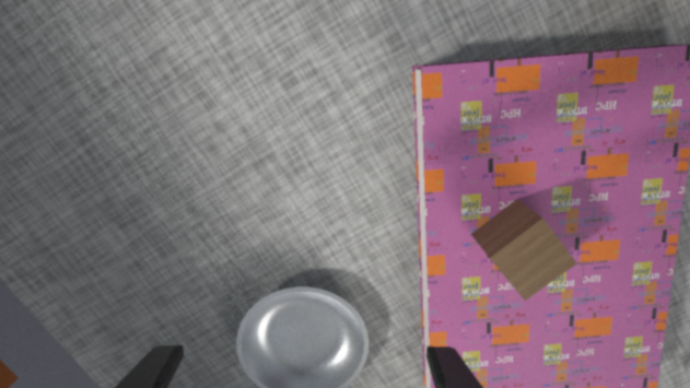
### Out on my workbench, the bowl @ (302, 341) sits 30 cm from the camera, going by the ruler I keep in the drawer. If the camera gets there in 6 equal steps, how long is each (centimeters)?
5 cm

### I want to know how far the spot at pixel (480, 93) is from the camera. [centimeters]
approximately 23.6 cm

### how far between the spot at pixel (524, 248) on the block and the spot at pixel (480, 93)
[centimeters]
approximately 8.1 cm

